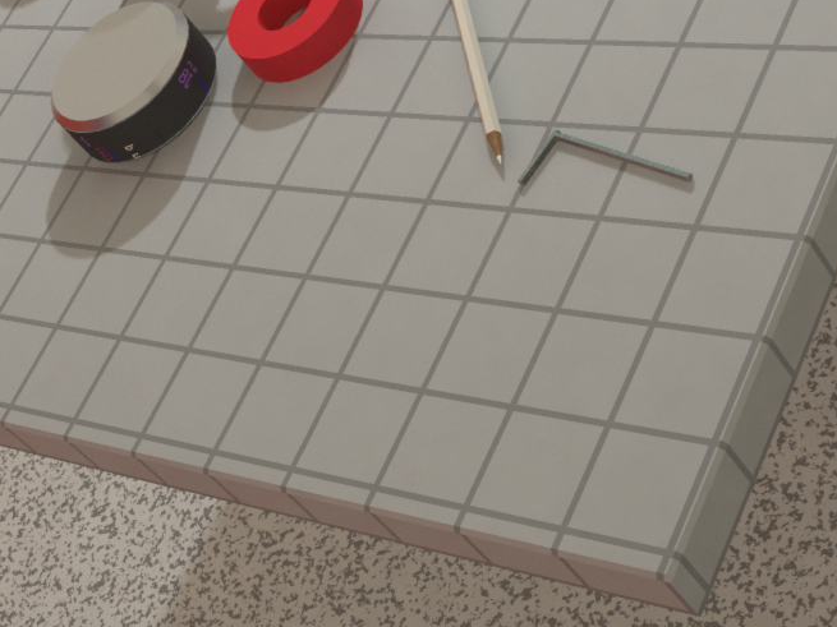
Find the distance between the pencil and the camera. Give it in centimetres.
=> About 95.3cm from the camera.
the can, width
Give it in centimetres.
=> Something like 8.3cm.
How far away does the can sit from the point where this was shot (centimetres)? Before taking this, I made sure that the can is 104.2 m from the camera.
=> It looks closer to 104.2cm, so I'd double-check that 104.2 m.
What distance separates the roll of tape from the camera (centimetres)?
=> I'd say 101.6cm.
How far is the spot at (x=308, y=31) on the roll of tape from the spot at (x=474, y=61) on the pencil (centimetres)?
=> About 9.9cm, straight-line.
